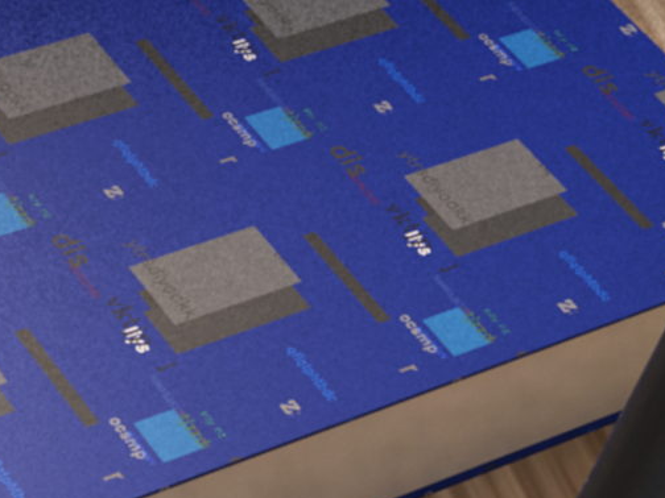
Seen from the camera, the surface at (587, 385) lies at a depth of 572 millimeters.
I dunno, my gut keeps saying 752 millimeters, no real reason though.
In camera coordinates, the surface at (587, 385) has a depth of 572 millimeters.
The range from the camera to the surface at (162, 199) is 565 millimeters.
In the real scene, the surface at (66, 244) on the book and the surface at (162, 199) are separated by 22 millimeters, point to point.
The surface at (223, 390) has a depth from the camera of 532 millimeters.
